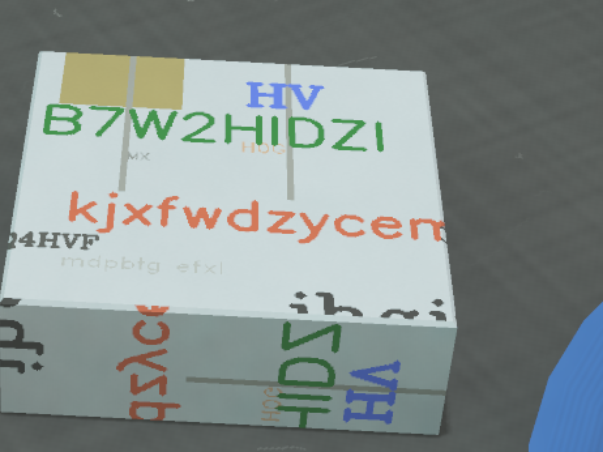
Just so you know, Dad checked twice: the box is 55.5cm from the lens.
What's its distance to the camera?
55.5cm

